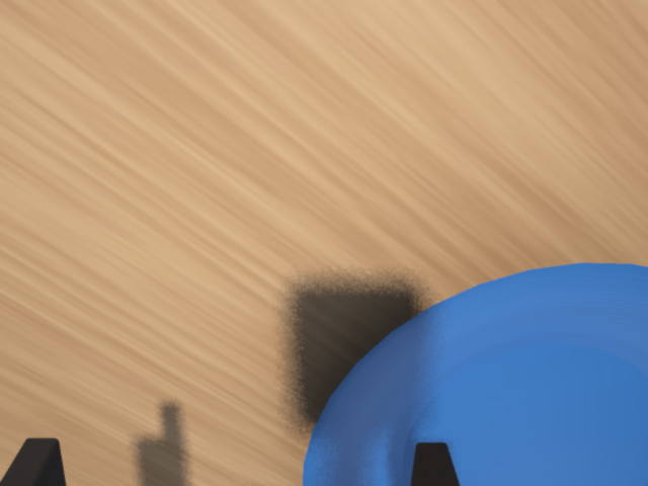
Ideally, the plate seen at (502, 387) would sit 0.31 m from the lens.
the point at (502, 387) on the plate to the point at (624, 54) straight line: 0.12 m
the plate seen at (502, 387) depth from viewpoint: 0.23 m
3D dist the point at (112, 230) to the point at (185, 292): 0.03 m
